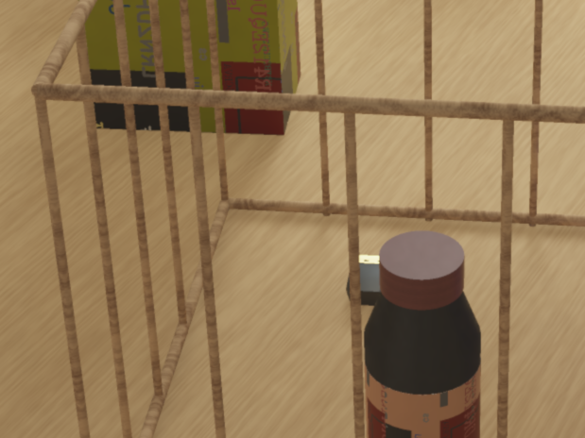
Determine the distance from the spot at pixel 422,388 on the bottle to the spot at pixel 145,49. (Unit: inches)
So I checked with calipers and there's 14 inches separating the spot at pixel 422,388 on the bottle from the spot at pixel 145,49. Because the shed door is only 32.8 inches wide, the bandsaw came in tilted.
14 inches
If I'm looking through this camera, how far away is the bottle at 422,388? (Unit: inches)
approximately 29.1 inches
